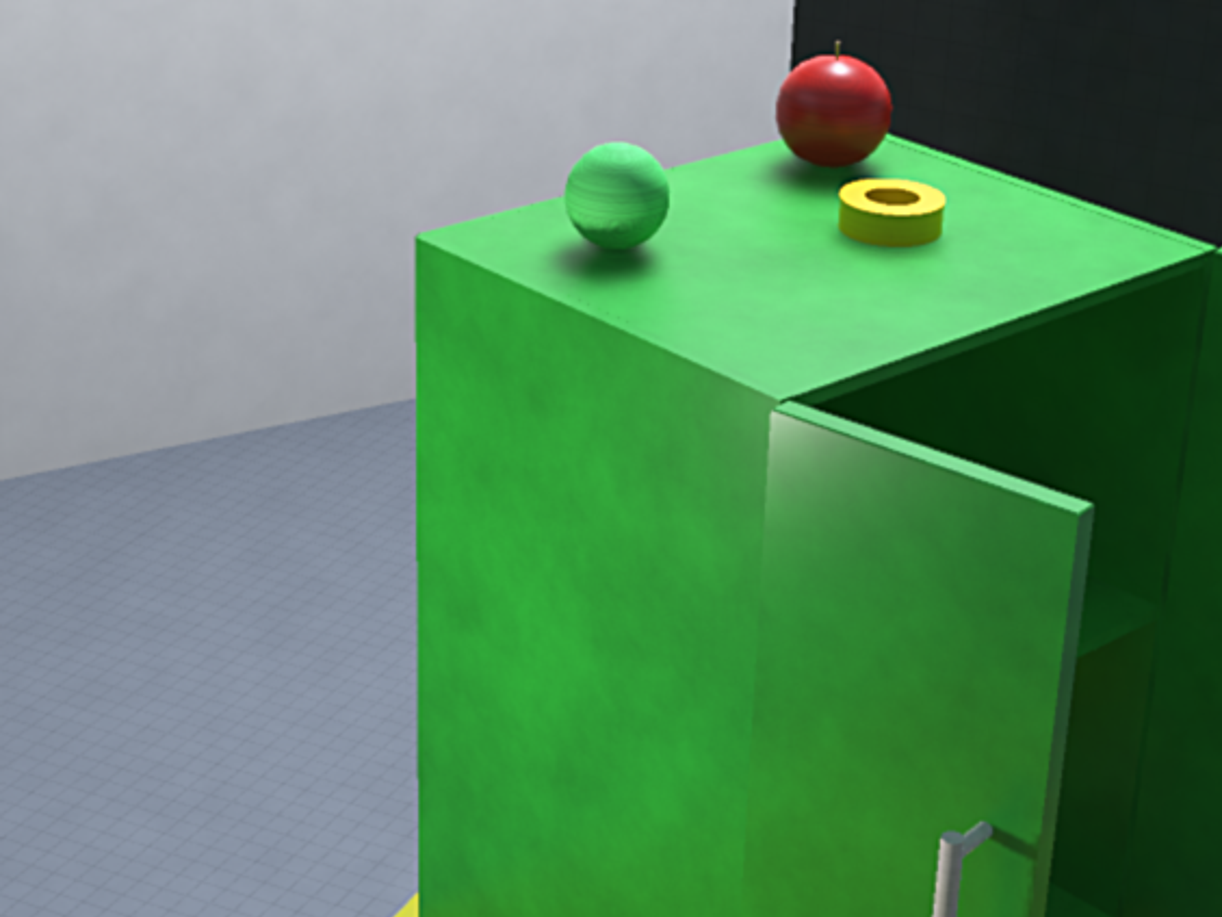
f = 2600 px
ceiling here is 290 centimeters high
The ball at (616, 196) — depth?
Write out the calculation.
Actual size ≈ 5.4 cm
Opposite edges: (566, 196), (668, 196)
Apparent size = 668 - 566 = 102 px
Distance from the camera = focal length * actual size / apparent size = 2600 * 5.4 / 102 = 137.6 cm
